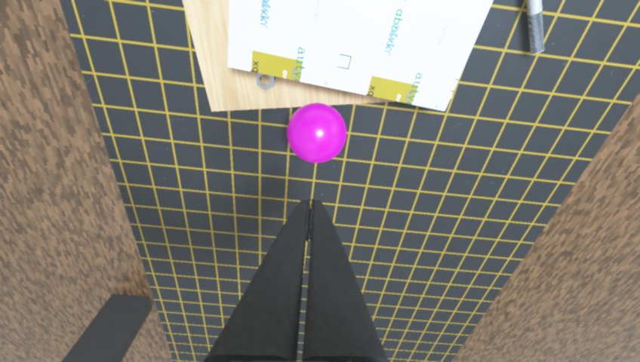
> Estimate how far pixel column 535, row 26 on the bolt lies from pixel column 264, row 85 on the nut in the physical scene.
about 11 in
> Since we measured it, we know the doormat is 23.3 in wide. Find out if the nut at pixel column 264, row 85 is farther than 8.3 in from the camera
yes
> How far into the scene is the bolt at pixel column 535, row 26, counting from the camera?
about 10.7 in
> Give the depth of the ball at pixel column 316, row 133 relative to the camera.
about 11.1 in
